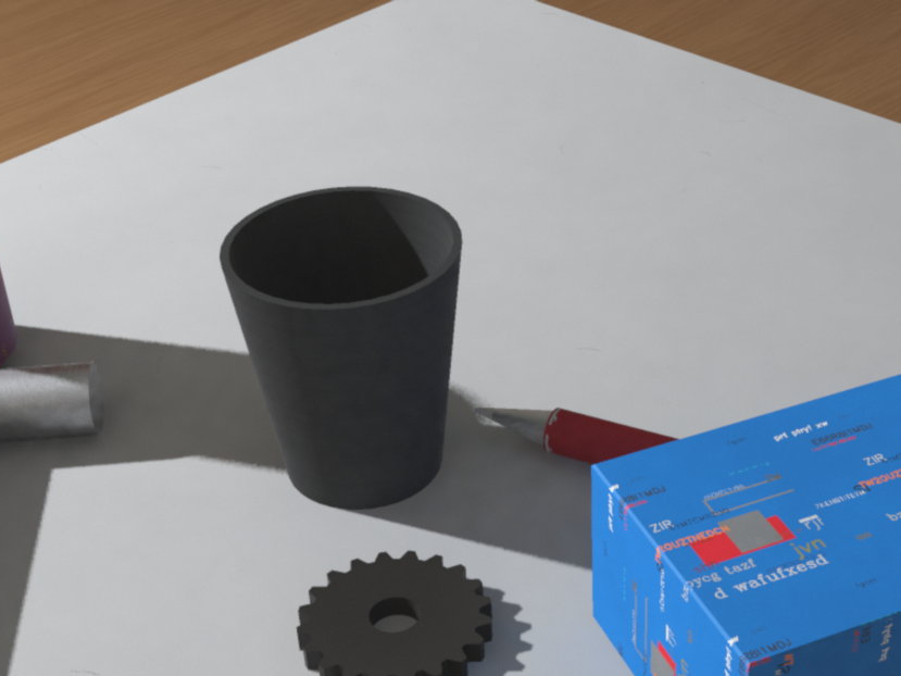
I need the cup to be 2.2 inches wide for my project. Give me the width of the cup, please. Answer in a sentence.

The span of the cup from edge to edge is 2.7 inches.

